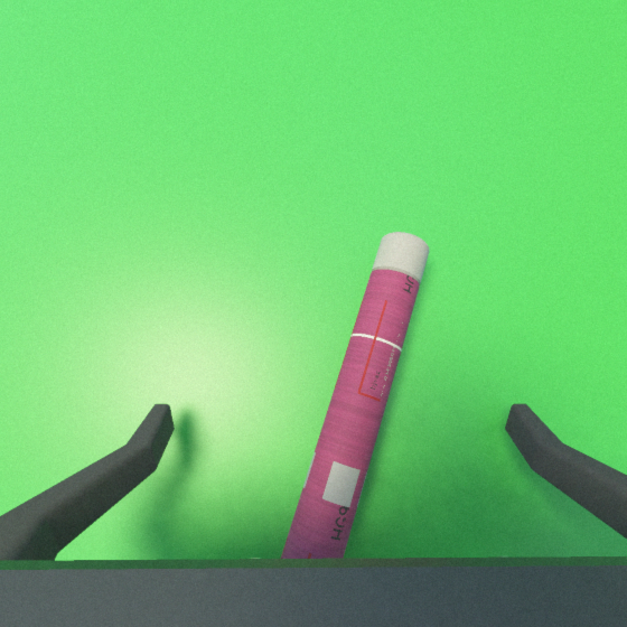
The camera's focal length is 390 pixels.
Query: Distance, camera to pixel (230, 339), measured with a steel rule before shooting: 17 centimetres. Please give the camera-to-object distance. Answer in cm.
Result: 17
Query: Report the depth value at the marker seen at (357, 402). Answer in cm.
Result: 14.3
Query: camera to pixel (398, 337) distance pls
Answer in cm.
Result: 15.1
